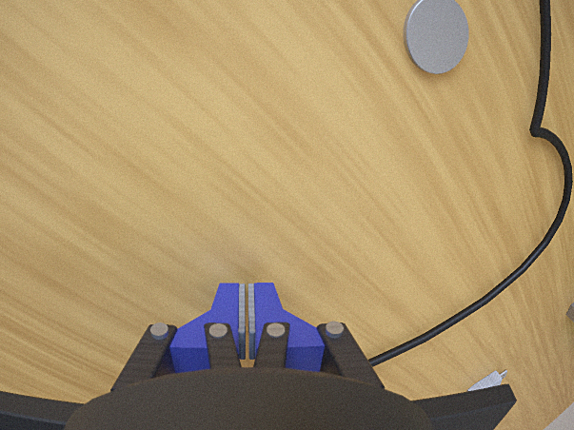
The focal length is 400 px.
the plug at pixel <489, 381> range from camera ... 224 mm
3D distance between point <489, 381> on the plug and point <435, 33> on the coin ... 220 mm
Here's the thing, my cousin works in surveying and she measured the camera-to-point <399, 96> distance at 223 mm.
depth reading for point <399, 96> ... 223 mm
